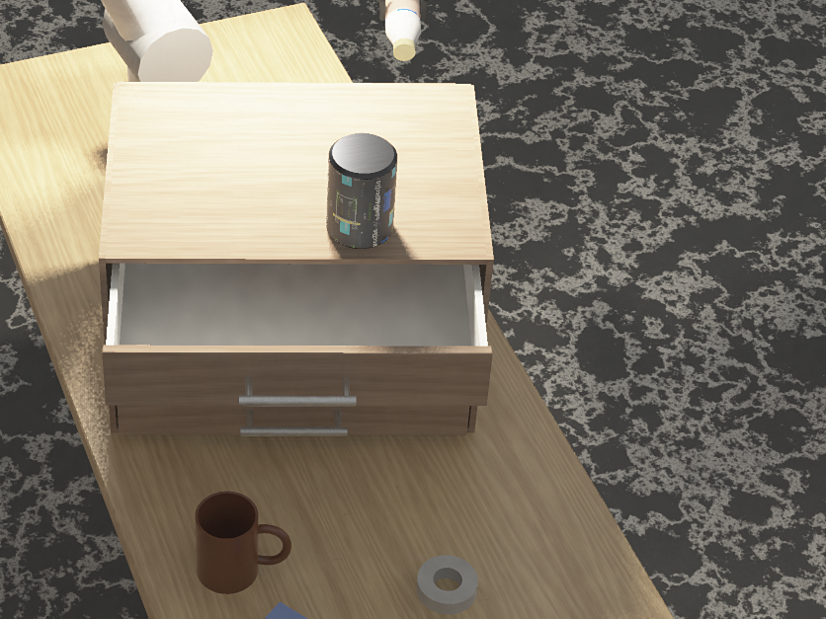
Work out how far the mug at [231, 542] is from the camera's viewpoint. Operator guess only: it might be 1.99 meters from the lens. about 2.22 meters
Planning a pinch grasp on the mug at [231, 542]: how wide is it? about 0.1 meters
